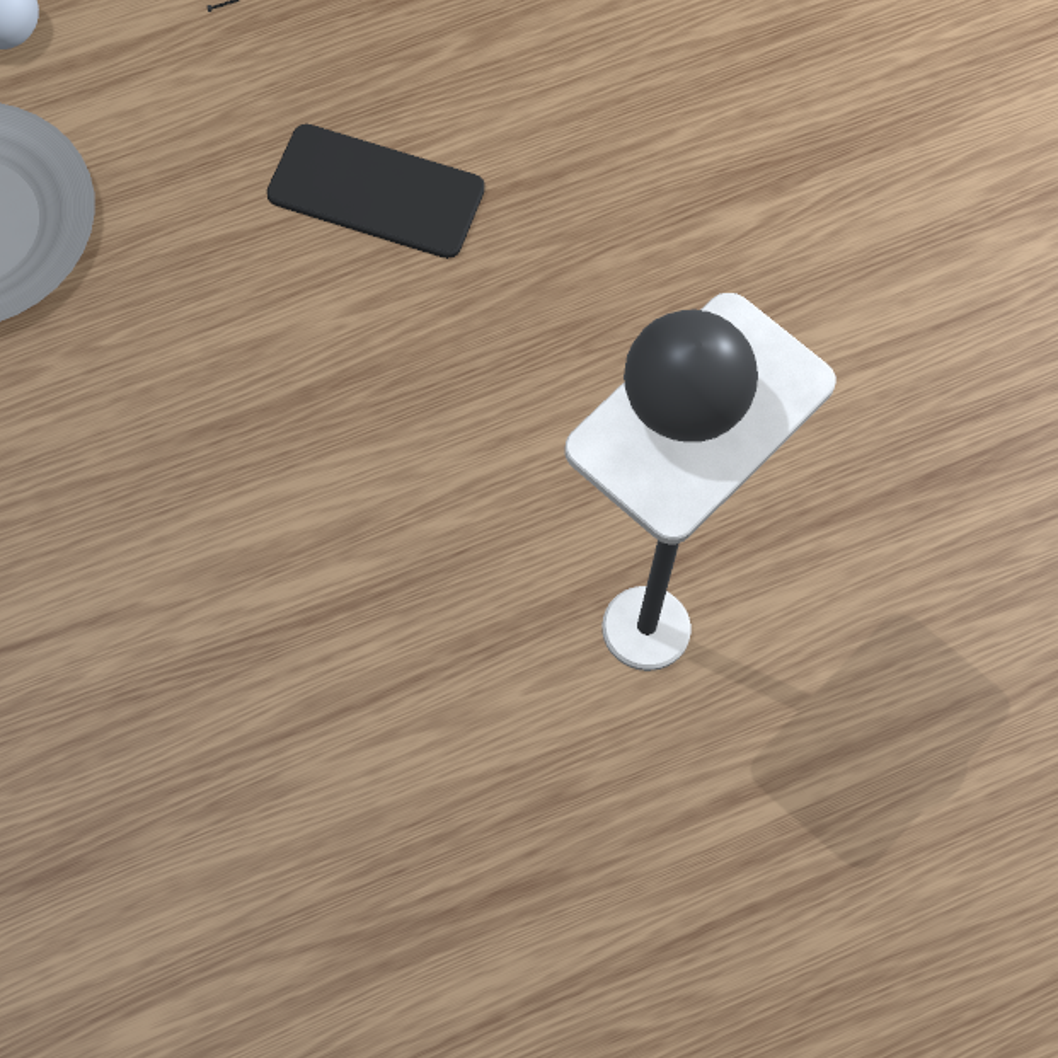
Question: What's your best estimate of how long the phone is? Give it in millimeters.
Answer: Looks like 146 millimetres.

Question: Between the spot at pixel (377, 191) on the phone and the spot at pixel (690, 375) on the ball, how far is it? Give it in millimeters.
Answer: ~525 millimetres

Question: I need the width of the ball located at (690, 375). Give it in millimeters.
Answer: About 65 millimetres across.

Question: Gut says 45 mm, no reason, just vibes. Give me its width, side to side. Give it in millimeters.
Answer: The ball located at (690, 375): about 65 millimetres.

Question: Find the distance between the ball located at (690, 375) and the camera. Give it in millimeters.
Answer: Roughly 1069 millimetres from the viewpoint.

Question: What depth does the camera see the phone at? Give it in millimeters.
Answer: Looks like 1550 millimetres.

